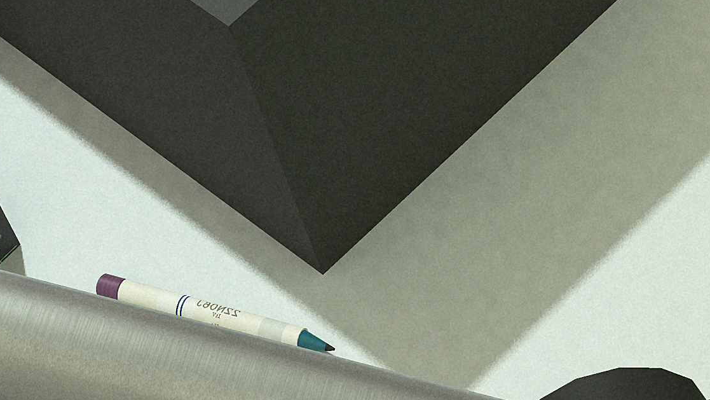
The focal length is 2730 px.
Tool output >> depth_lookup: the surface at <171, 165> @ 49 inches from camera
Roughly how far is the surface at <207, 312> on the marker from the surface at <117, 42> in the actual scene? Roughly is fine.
5 inches
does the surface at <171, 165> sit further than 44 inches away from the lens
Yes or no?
yes
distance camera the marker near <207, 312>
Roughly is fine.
46 inches
